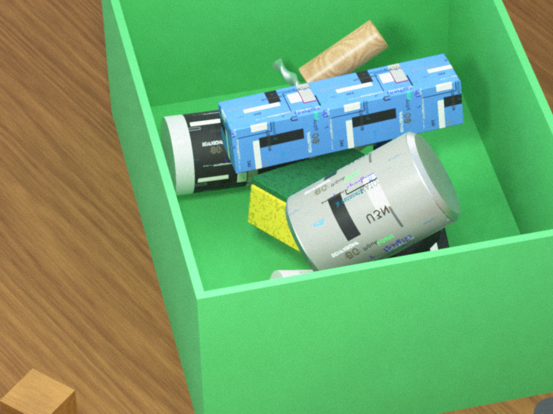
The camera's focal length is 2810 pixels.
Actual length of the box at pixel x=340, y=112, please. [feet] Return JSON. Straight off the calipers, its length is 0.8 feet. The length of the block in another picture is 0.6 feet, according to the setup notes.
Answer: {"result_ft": 0.8}
